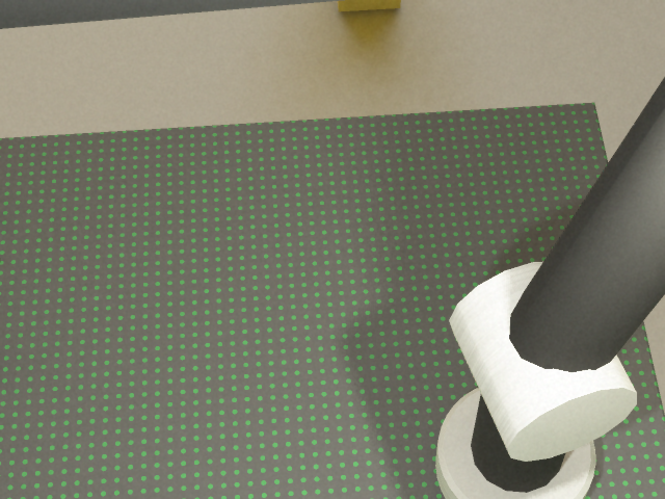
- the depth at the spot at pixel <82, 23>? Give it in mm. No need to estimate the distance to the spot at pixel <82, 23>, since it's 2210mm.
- 2210mm
